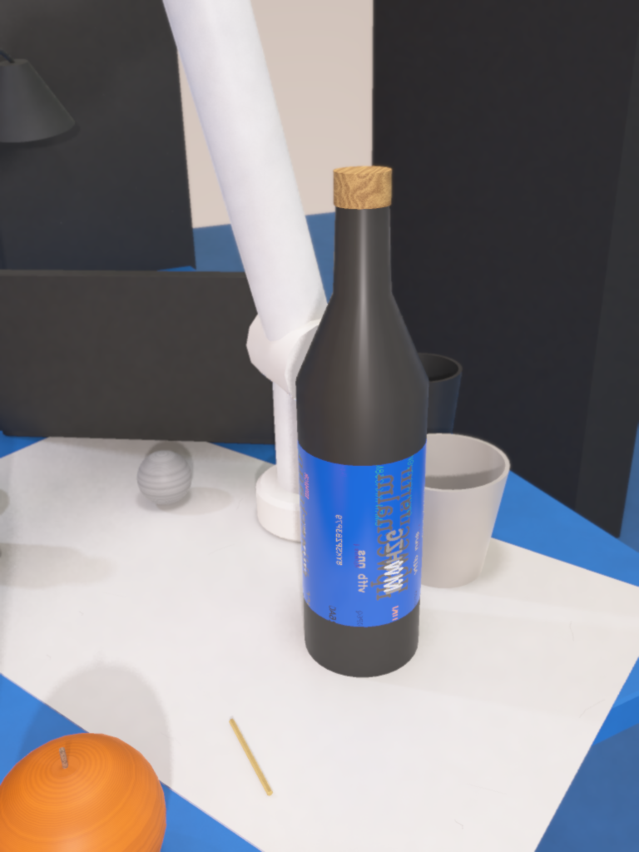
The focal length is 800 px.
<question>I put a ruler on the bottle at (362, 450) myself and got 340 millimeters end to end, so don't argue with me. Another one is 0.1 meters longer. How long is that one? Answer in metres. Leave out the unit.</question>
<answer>0.44</answer>
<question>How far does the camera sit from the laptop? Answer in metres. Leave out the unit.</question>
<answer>0.825</answer>
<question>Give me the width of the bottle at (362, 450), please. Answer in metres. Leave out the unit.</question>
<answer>0.082</answer>
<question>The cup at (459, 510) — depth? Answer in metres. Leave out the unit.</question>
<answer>0.61</answer>
